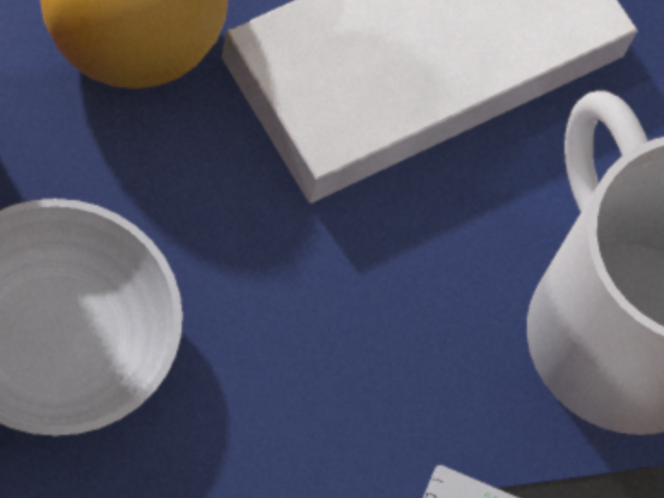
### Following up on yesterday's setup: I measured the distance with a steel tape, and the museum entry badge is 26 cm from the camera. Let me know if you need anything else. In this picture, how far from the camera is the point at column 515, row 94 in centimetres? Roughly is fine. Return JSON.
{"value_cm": 82}

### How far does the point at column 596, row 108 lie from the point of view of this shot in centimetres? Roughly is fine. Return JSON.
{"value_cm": 75}

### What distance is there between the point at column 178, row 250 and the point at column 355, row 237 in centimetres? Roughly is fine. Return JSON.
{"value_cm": 7}

